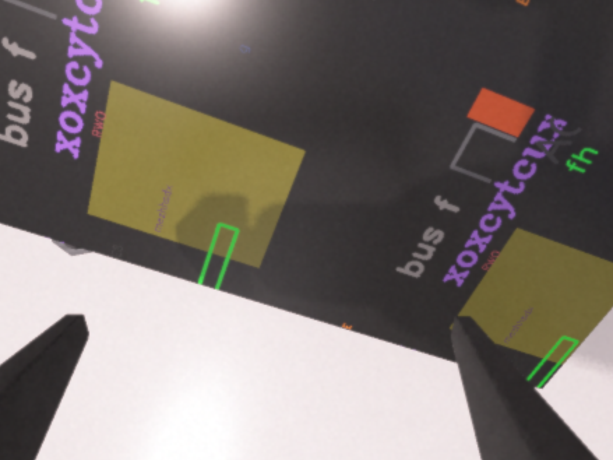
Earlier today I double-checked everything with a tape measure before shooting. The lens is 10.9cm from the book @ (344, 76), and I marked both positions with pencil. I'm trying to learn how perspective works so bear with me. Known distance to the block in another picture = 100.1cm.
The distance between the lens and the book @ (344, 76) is 10.9cm.
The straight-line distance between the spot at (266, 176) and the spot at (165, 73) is 3.5cm.
